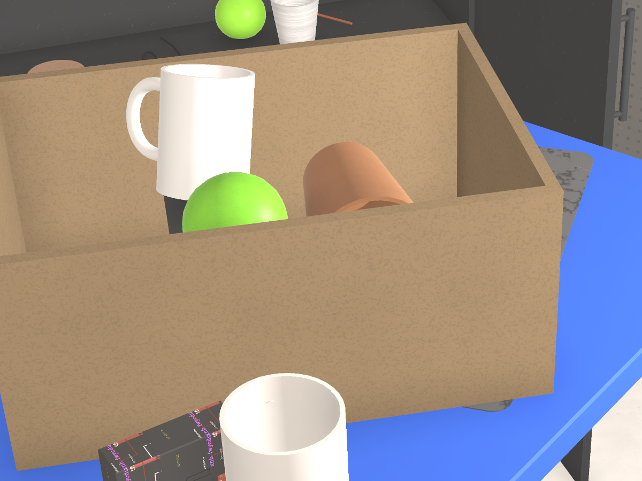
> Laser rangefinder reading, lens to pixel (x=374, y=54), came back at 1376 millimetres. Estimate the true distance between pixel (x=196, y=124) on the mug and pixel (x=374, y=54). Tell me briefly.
Straight-line distance, pixel (x=196, y=124) on the mug to pixel (x=374, y=54): 222 millimetres.
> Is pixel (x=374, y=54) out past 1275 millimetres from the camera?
Yes.
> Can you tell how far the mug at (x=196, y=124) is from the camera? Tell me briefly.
The z-distance from the camera to the mug at (x=196, y=124) is 1231 millimetres.
